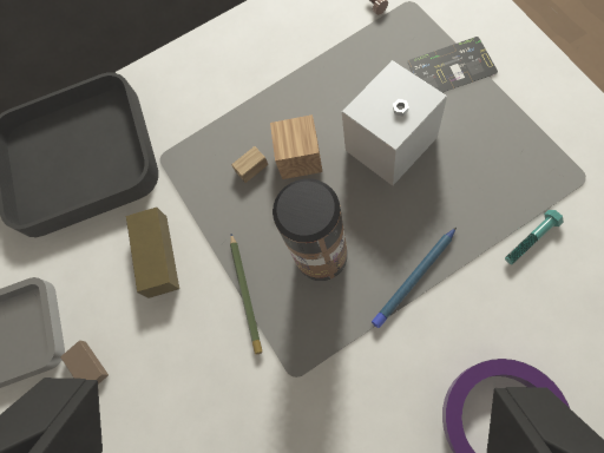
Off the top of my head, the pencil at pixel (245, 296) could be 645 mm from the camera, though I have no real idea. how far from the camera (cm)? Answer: Roughly 50.6 cm.
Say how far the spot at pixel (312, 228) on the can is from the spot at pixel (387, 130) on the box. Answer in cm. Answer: Roughly 14 cm.
